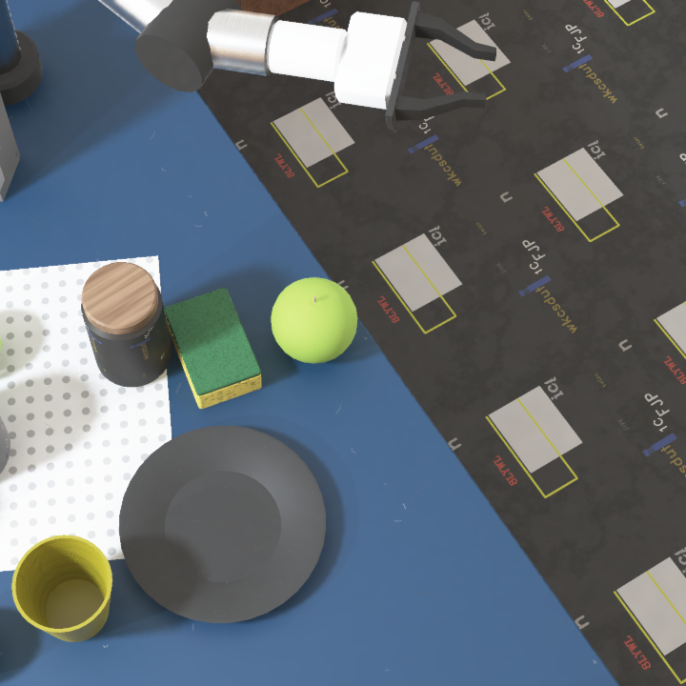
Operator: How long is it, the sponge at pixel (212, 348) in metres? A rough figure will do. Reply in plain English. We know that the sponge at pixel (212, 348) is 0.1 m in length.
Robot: 0.1 m end to end.
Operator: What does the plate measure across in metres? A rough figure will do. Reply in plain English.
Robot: 0.2 m
